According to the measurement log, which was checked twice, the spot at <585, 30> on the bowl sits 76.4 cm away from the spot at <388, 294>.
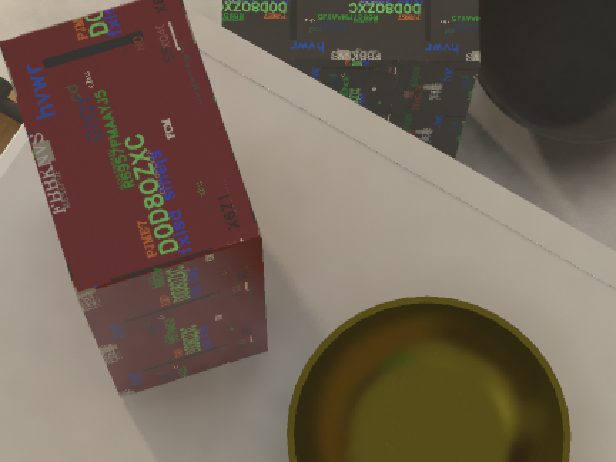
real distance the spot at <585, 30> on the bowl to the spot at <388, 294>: 76.4 cm
